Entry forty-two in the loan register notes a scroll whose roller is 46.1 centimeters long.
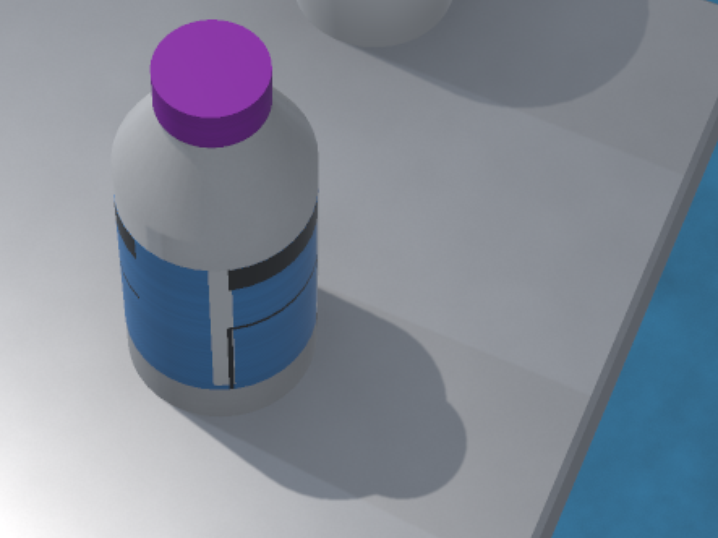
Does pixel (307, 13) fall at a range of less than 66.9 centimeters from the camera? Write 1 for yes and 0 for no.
0
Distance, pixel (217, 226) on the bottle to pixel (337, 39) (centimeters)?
About 16.1 centimeters
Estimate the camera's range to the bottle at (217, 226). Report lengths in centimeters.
About 72.8 centimeters
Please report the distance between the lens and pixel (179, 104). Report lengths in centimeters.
About 70.6 centimeters
